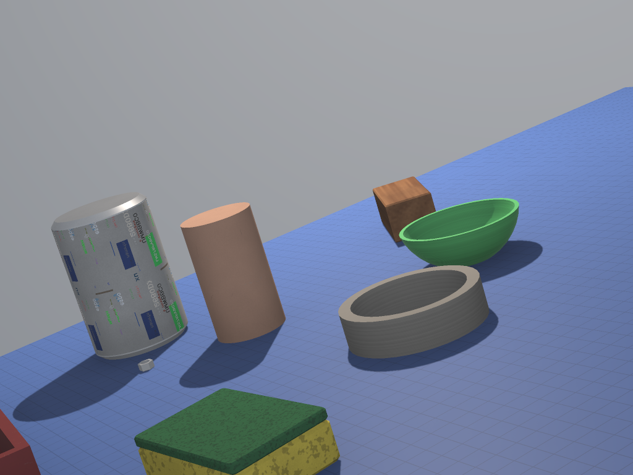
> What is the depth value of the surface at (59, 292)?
Approximately 3.665 m.
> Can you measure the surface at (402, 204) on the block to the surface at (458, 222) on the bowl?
Approximately 0.078 m.
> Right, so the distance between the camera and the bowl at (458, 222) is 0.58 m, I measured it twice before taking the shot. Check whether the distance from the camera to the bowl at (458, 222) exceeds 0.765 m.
No.
